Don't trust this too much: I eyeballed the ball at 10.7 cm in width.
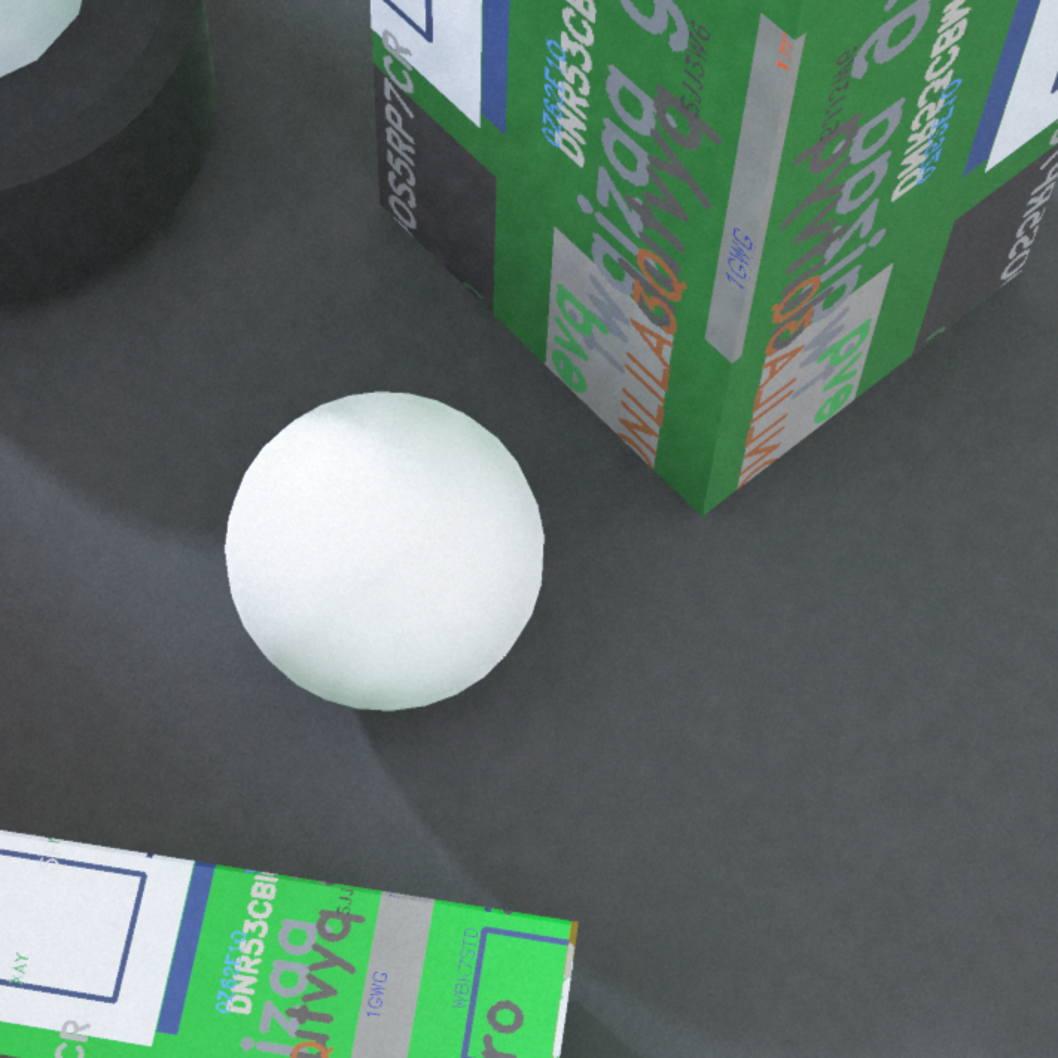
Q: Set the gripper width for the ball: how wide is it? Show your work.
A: Distance from the camera: about 29.8 cm
Opposite edges: (273, 439), (497, 663)
Span in pixels = sqrt((497 - 273)^2 + (663 - 439)^2) = 317 px
Focal length: about 2270 px
True span = distance from the camera * span in pixels / focal length = 29.8 * 317 / 2270 = 4.2 cm
